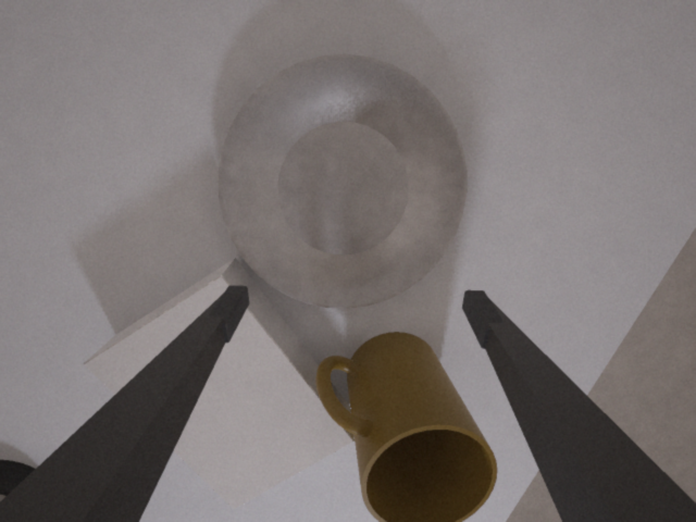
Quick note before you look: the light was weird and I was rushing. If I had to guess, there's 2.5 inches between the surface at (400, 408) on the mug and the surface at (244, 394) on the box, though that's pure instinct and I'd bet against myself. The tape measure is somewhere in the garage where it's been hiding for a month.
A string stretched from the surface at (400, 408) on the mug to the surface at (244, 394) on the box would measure 4.6 inches.
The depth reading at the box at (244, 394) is 10 inches.
